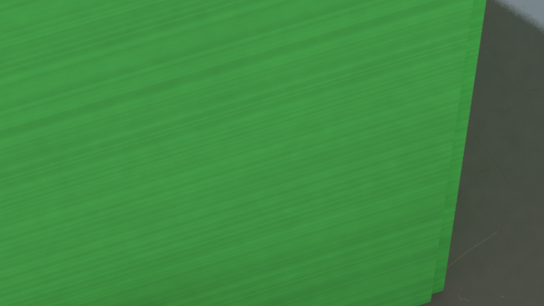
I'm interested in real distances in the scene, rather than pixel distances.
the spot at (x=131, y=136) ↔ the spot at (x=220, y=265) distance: 13 cm
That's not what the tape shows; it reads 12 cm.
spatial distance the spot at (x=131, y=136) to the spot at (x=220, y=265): 12 cm
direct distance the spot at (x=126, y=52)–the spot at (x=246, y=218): 15 cm
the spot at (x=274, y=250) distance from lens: 132 cm
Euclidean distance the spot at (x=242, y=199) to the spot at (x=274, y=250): 5 cm
